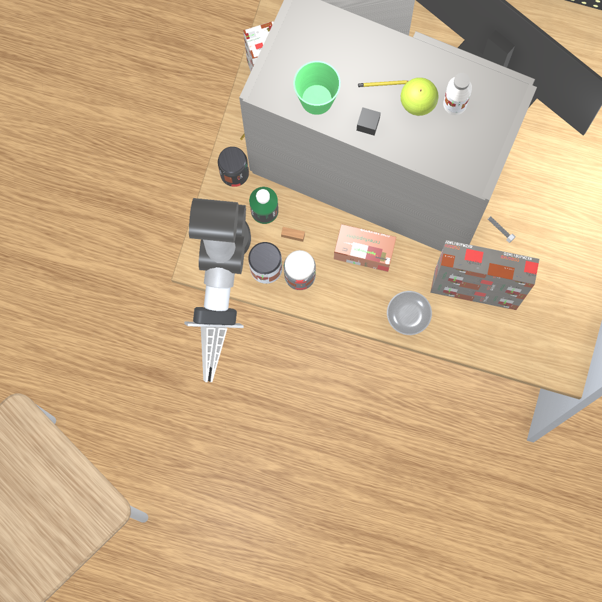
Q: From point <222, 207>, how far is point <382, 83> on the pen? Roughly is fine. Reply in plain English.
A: A string stretched from point <382, 83> on the pen to point <222, 207> would measure 0.4 m.
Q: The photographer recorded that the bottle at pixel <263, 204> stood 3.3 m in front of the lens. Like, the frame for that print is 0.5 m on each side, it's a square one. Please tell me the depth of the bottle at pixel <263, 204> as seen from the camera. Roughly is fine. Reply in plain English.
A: The z-distance from the camera to the bottle at pixel <263, 204> is 3.3 m.
